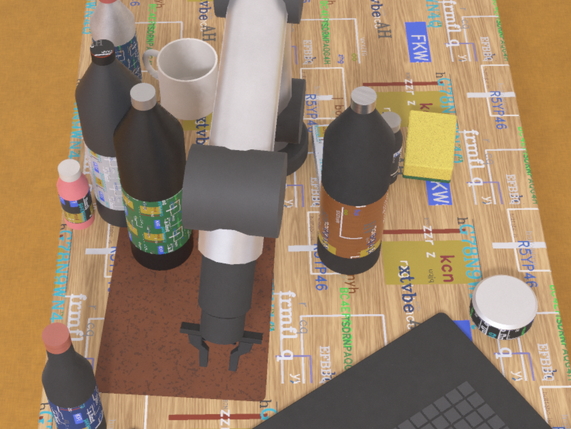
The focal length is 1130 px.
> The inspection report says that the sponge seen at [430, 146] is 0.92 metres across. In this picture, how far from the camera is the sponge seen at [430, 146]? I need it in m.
The camera is 1.64 metres from the sponge seen at [430, 146].
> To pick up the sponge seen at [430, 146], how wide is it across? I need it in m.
I think there's been a mix-up: it looks like 0.07 metres, not 0.92 metres.
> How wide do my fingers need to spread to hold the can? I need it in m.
0.08 metres wide.
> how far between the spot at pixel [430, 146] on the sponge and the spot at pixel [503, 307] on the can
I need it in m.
0.28 metres
